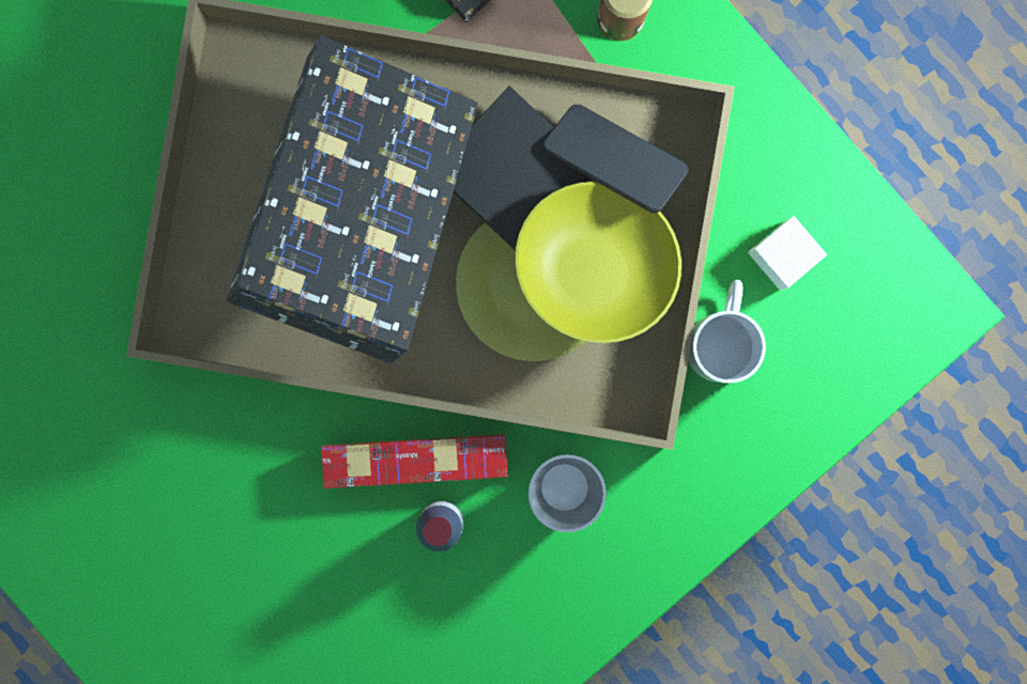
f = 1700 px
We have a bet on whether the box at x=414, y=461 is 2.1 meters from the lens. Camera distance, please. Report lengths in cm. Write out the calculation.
Actual size ≈ 4.7 cm
Opposite edges: (412, 439), (415, 482)
Size in pixels = √((415 - 412)² + (482 - 439)²) = 43 px
Depth = focal length × actual size / size in pixels = 1700 × 4.7 / 43 = 185.8 cm
